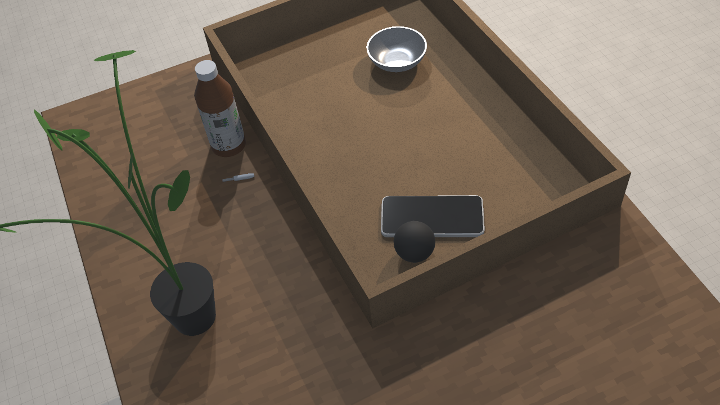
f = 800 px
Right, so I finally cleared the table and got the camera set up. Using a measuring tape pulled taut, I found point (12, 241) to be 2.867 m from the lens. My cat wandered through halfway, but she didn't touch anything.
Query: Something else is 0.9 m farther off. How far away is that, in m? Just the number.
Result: 3.767
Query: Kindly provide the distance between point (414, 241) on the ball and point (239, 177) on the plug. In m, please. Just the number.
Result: 0.428
